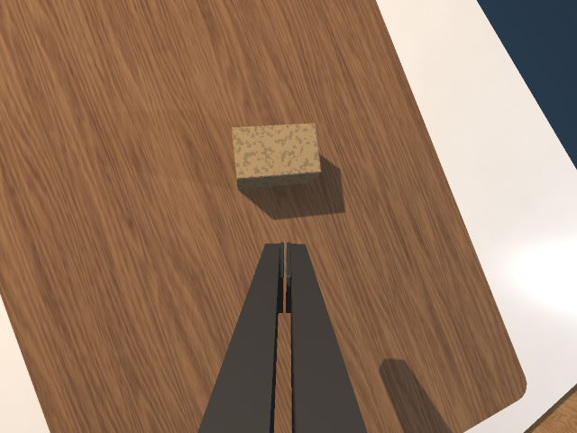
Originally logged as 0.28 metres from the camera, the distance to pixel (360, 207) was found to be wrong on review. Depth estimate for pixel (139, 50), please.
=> 0.263 metres.
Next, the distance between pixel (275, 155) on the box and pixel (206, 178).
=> 0.073 metres.
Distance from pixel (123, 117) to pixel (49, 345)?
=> 0.193 metres.
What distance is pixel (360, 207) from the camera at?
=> 0.284 metres.
